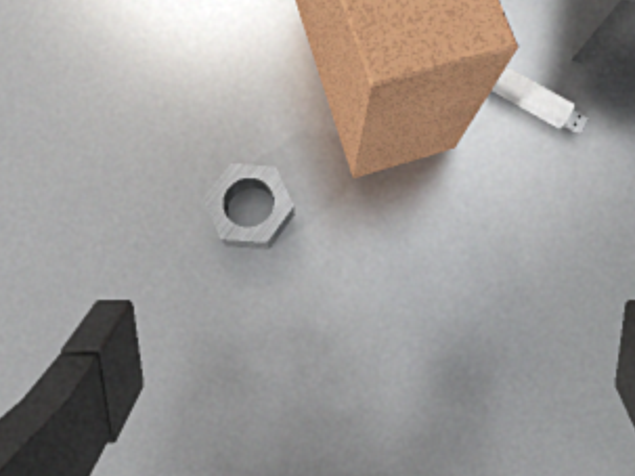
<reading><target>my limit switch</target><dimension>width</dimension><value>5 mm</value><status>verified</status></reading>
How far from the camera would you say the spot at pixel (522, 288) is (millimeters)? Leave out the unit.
244
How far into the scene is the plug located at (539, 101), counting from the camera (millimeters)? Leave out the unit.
248
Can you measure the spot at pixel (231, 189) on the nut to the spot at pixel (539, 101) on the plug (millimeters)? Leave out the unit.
115
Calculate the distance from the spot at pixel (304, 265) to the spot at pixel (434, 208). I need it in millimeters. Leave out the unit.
50
